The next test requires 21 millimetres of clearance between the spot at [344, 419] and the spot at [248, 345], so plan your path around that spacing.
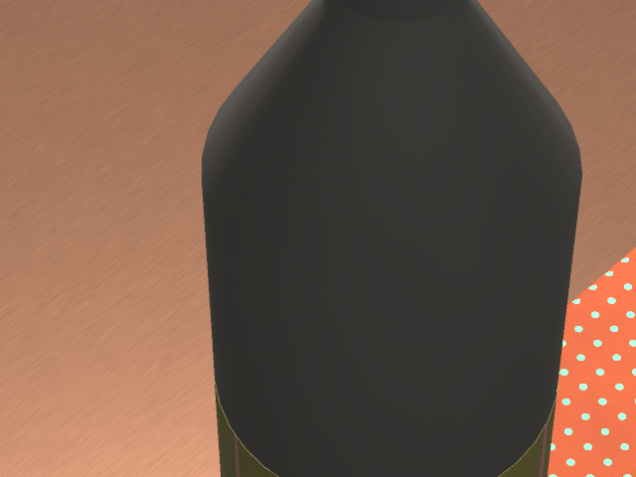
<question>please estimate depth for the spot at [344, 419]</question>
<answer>Approx. 578 millimetres.</answer>
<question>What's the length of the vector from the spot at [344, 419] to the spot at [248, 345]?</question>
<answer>Approx. 28 millimetres.</answer>
